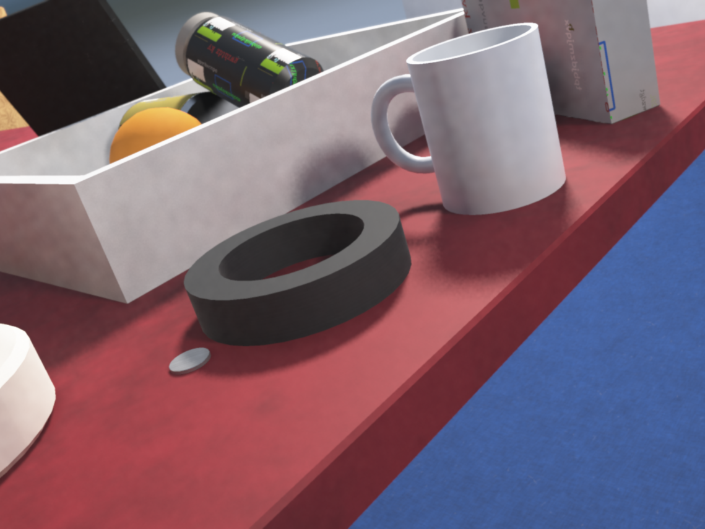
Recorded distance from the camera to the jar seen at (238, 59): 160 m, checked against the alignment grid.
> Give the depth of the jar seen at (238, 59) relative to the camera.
It looks closer to 0.573 m, so I'd double-check that 160 m.
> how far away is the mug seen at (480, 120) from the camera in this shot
0.383 m.
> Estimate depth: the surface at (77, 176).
0.429 m.
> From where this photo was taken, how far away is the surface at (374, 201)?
0.401 m.
